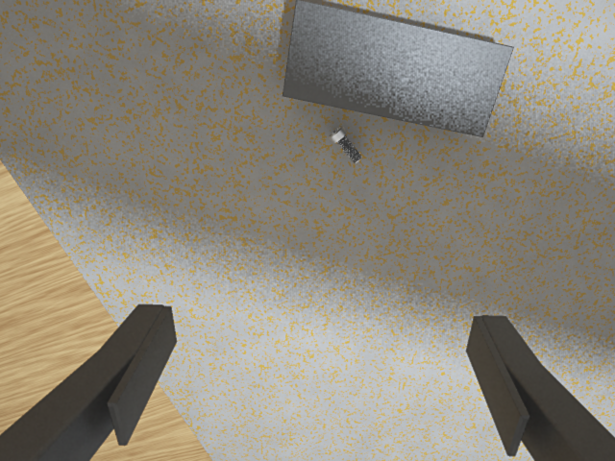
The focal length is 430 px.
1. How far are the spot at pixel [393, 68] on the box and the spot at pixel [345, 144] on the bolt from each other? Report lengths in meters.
0.075 m.
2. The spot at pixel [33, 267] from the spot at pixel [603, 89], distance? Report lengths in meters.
1.31 m.
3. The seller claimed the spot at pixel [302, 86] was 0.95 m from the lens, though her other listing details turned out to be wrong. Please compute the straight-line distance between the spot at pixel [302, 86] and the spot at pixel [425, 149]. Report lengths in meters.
0.122 m.
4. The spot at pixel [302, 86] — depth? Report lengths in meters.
0.316 m.
